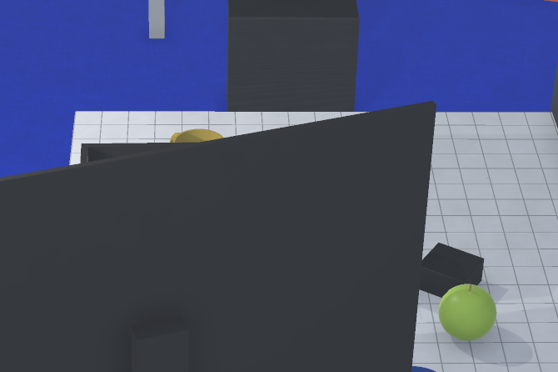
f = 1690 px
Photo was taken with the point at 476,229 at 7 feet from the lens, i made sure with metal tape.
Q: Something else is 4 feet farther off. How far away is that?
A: That would be 11 feet.
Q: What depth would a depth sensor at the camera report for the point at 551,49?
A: That's 13.6 feet.
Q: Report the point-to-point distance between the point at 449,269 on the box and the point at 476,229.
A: I get 0.5 feet.
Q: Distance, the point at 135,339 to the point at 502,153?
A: It comes to 2.9 feet.
